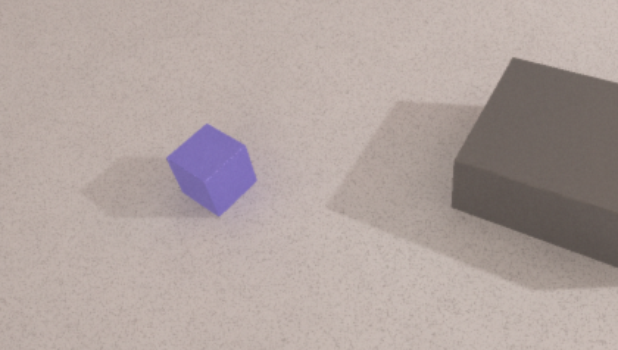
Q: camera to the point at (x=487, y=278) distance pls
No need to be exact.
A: 36 cm
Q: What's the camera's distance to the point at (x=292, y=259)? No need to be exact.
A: 39 cm
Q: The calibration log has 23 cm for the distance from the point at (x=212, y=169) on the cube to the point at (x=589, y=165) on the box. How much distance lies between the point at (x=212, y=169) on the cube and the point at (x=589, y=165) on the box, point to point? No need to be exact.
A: 23 cm
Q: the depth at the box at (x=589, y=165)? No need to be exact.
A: 35 cm
